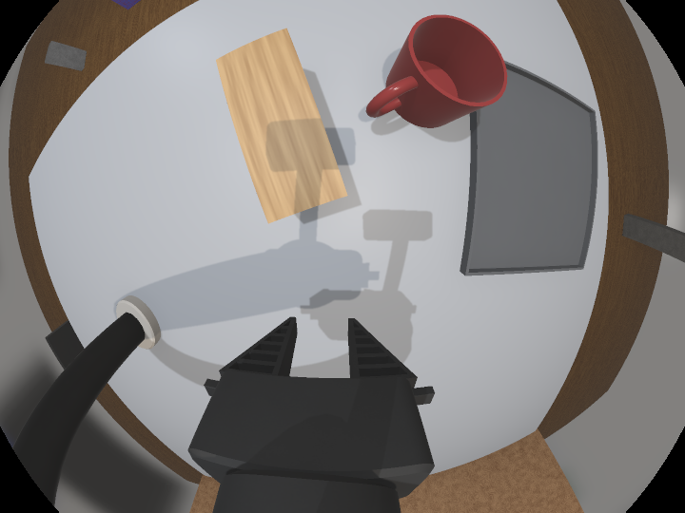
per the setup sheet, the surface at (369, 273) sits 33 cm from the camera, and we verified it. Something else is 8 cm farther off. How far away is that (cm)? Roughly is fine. 41 cm
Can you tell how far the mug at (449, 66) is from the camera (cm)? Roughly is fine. 22 cm
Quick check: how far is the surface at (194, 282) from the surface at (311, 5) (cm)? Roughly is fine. 47 cm
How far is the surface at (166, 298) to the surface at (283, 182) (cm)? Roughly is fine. 34 cm
